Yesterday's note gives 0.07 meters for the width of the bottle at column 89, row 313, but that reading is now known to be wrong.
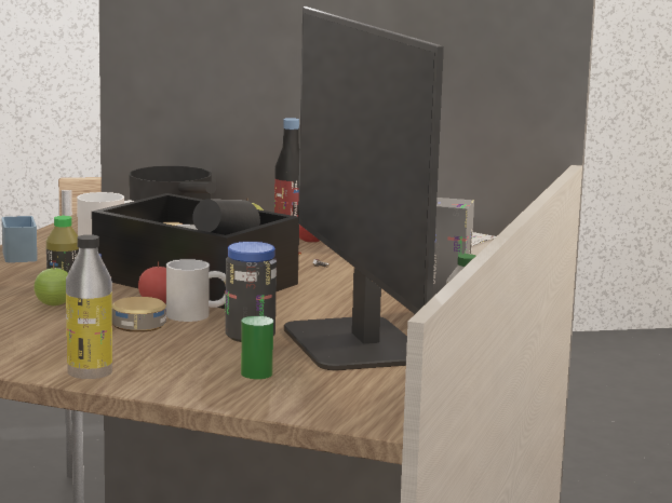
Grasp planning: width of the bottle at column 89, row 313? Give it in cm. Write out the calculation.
Depth: about 202.7 cm
Edge pixels: (66, 306), (111, 306)
Size in the image = 111 - 66 = 45 px
Focal length: about 1460 px
Actual size = depth * size in the image / focal length = 202.7 * 45 / 1460 = 6.2 cm
